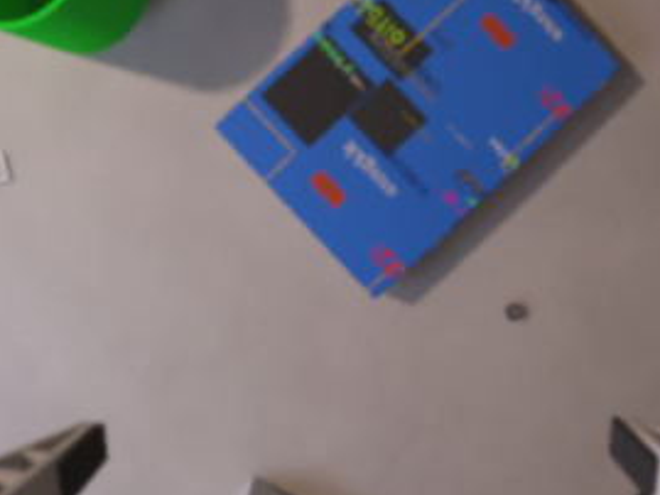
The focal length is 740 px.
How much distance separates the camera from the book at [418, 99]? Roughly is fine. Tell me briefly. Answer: Somewhere near 38 cm.
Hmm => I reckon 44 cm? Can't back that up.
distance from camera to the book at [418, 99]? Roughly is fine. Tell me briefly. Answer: 38 cm from the camera.
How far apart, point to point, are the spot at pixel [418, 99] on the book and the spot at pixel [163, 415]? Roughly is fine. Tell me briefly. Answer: Estimated: 24 cm.
